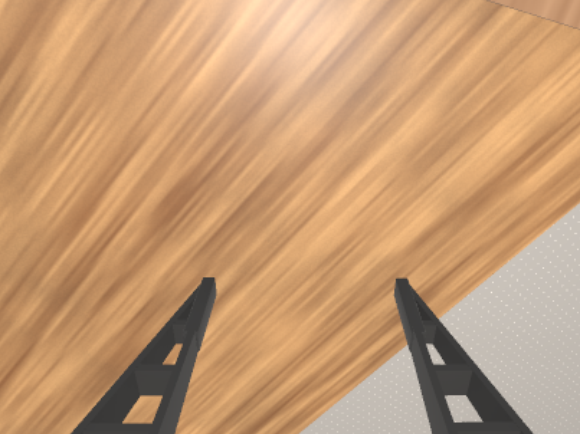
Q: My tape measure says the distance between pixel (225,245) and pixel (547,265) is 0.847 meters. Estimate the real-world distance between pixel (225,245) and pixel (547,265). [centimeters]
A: 84.7 centimeters
